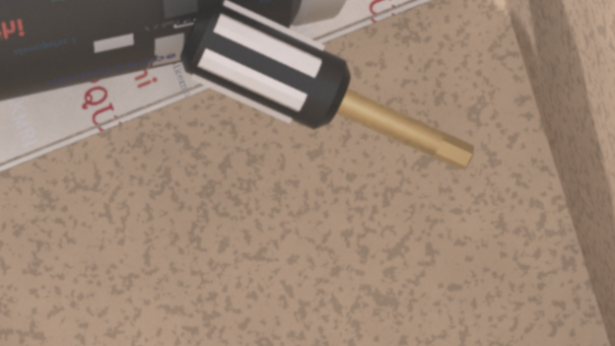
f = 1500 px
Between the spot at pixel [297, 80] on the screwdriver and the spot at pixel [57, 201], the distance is 11.8 cm.
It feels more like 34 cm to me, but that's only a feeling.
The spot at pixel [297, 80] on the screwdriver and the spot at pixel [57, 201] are 11.8 cm apart.
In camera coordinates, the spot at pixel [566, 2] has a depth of 39.6 cm.
